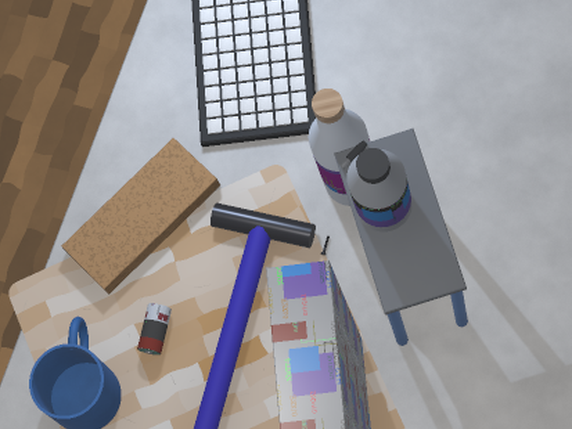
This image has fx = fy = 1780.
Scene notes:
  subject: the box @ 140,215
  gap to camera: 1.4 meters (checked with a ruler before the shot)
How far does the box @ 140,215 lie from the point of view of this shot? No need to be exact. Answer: 1.4 meters
